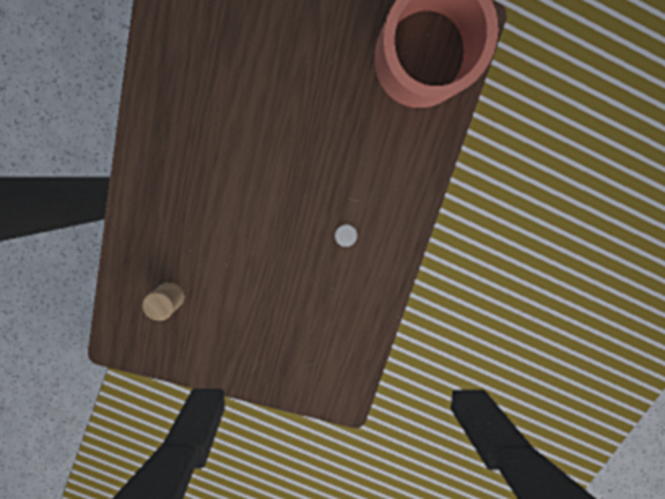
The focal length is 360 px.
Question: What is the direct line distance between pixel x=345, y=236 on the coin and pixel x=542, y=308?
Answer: 9.2 in

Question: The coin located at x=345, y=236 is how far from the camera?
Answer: 15.5 in

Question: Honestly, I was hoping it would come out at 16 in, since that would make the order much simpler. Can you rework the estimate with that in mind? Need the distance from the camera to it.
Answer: 15.5 in

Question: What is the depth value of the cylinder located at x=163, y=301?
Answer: 14.2 in

